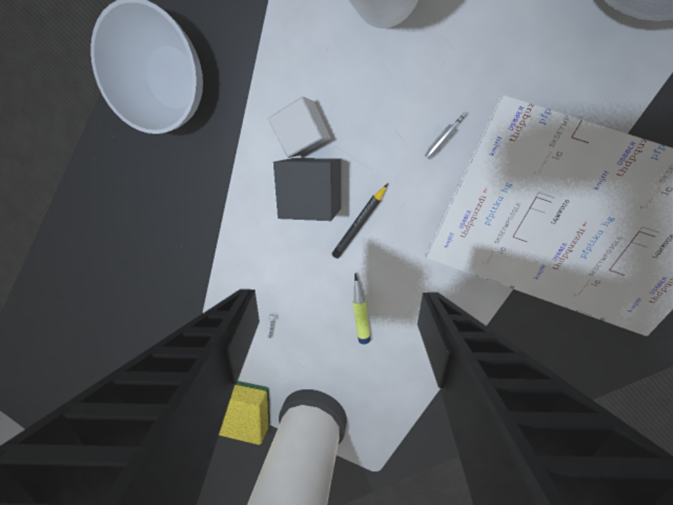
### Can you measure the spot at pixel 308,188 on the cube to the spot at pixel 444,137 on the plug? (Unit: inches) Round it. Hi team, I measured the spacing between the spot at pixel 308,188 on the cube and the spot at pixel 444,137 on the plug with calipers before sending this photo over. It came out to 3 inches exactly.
3

